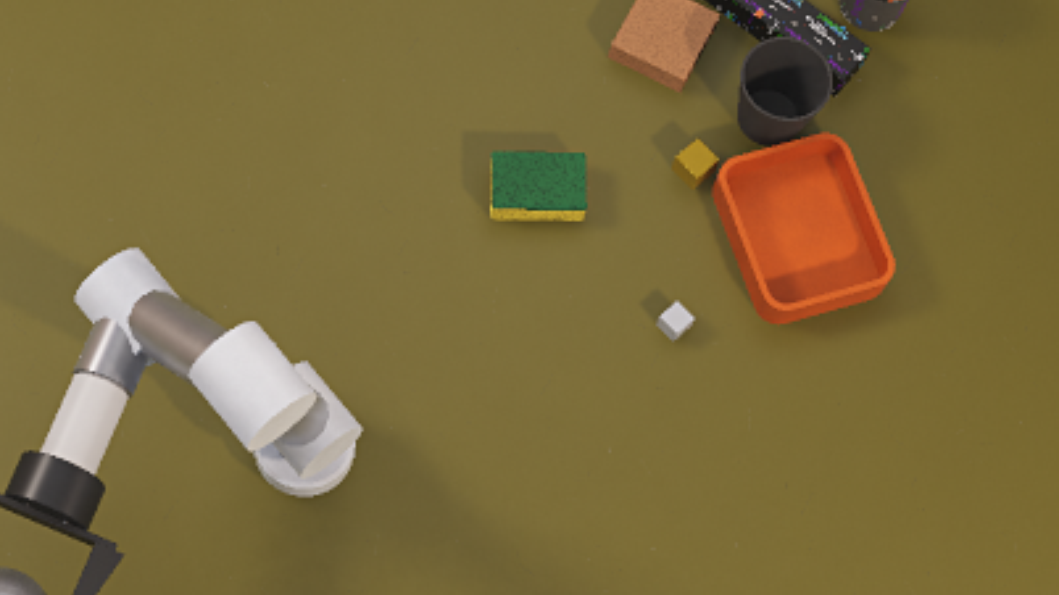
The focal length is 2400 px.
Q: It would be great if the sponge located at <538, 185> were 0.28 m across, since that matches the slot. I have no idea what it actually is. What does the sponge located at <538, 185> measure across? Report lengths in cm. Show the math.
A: Depth ≈ 225.3 cm
Opposite edges: (538, 154), (538, 219)
Span in the image = 219 − 154 = 65 px
True span = depth × span in the image / focal length = 225.3 × 65 / 2400 = 6.1 cm
